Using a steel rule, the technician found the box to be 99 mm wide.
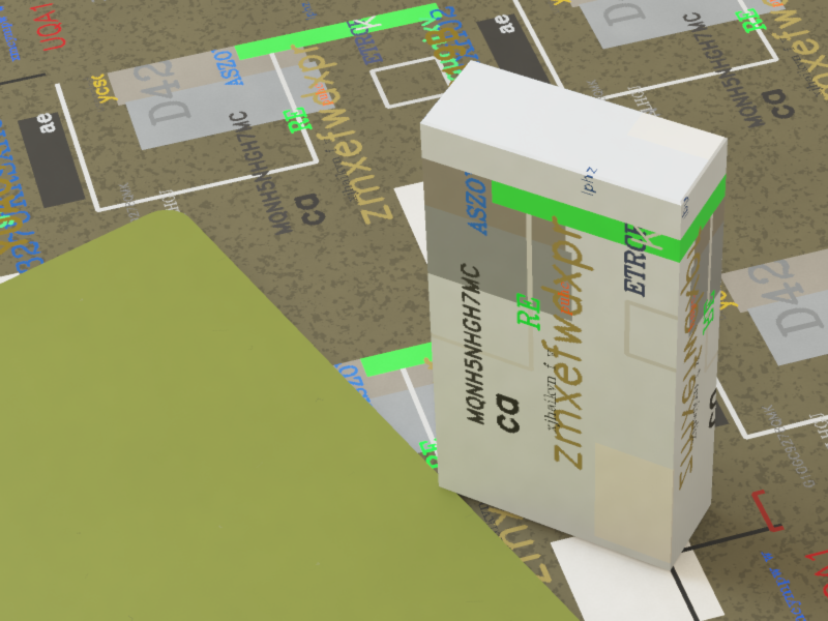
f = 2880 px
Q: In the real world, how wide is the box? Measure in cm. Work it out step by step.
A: Actual size = 9.9 cm (from the question)
There's nothing to calculate: the width is 9.9 cm.
